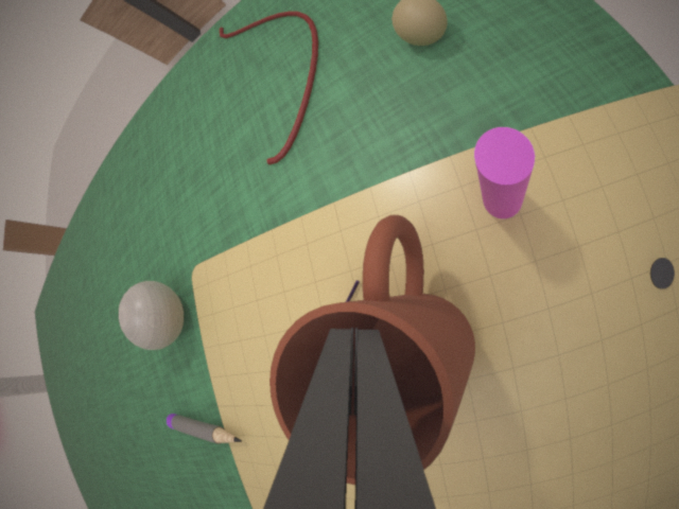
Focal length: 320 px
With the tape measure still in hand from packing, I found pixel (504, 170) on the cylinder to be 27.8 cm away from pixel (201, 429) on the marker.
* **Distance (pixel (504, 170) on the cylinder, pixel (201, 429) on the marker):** 27.8 cm
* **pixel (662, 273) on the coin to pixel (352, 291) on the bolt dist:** 17.7 cm
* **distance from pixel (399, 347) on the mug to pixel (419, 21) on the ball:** 18.9 cm
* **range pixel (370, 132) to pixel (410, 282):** 10.1 cm
